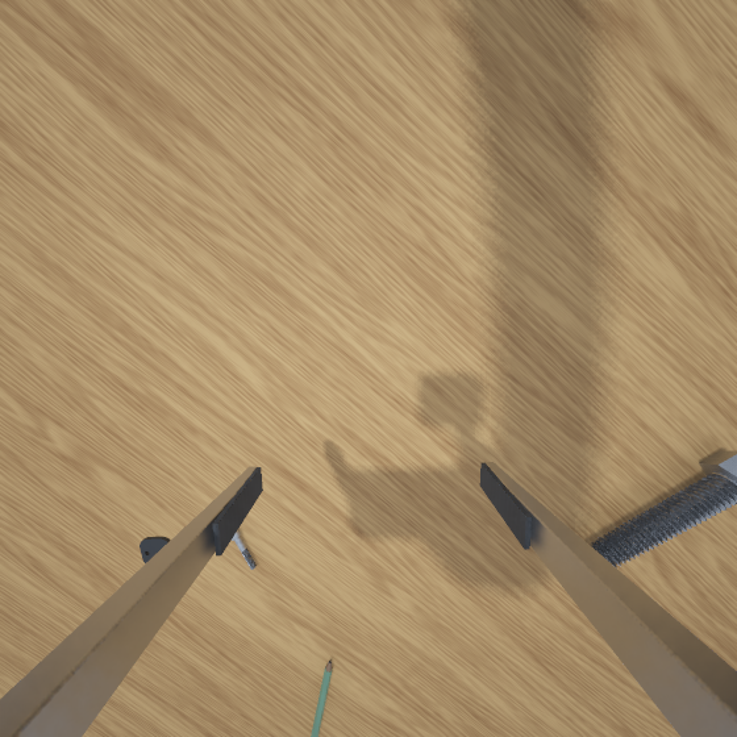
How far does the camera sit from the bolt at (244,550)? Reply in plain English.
In camera coordinates, the bolt at (244,550) has a depth of 229mm.
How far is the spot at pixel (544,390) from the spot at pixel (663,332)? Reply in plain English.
A string stretched from the spot at pixel (544,390) to the spot at pixel (663,332) would measure 87mm.
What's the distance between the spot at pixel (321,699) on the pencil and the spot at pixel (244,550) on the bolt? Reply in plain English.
The Euclidean distance from the spot at pixel (321,699) on the pencil to the spot at pixel (244,550) on the bolt measures 165mm.
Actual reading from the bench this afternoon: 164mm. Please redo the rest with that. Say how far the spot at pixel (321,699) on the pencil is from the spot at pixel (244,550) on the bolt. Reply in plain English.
The Euclidean distance from the spot at pixel (321,699) on the pencil to the spot at pixel (244,550) on the bolt measures 164mm.
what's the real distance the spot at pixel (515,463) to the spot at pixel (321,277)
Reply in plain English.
Going straight from the spot at pixel (515,463) to the spot at pixel (321,277) covers 200mm.
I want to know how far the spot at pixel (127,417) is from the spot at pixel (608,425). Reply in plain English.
The direct distance between the spot at pixel (127,417) and the spot at pixel (608,425) works out to 368mm.
